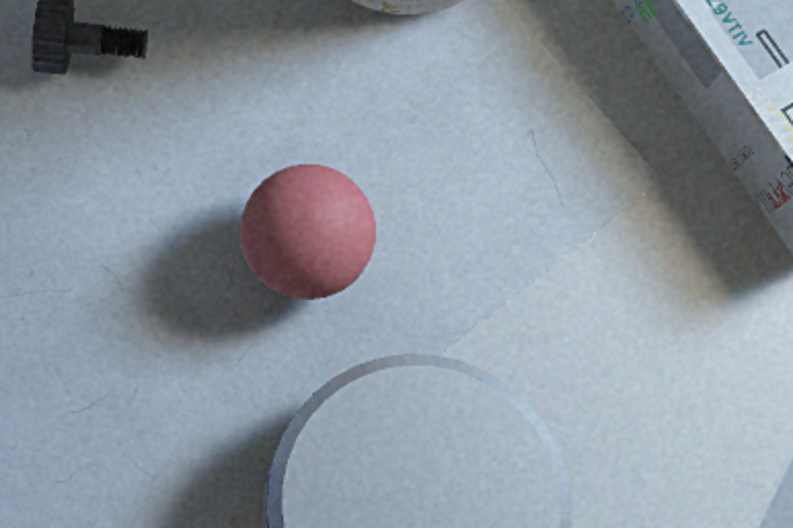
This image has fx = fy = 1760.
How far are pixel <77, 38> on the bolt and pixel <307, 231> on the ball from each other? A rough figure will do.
roughly 10 centimetres
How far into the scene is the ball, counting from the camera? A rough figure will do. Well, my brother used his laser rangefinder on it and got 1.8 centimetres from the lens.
It looks closer to 50 centimetres, so I'd double-check that 1.8 centimetres.
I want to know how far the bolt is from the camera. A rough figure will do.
roughly 54 centimetres
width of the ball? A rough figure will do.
roughly 4 centimetres
